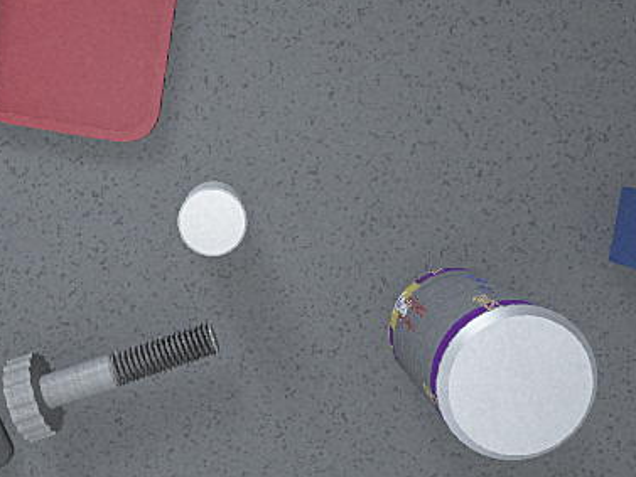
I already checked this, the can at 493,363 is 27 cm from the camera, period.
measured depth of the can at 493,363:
27 cm
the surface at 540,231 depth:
35 cm
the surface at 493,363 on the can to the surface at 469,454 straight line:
11 cm
